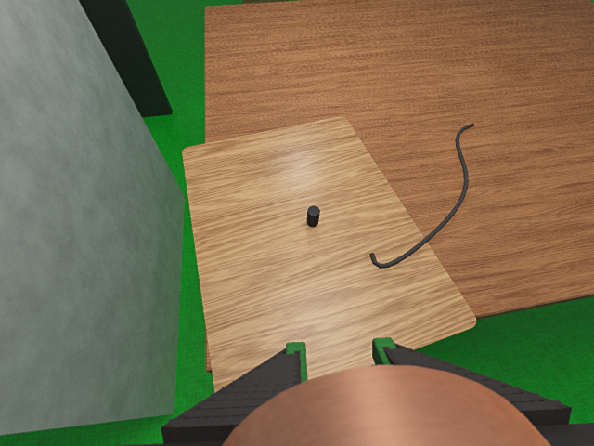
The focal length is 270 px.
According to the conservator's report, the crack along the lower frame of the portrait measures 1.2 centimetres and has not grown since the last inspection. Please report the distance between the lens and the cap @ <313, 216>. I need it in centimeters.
39.1
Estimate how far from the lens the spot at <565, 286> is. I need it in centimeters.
37
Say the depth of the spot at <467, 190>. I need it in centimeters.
45.9
